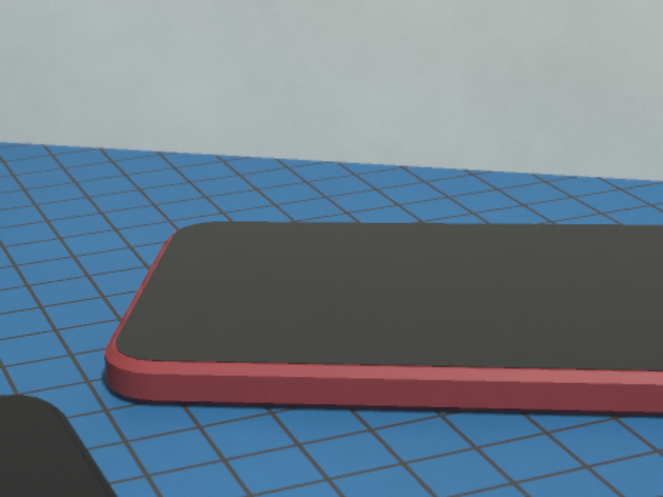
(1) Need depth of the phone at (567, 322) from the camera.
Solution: 286 mm
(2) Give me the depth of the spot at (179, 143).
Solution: 417 mm
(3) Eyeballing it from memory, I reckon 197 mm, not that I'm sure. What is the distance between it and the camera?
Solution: 417 mm
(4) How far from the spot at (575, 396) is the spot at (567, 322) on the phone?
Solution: 22 mm
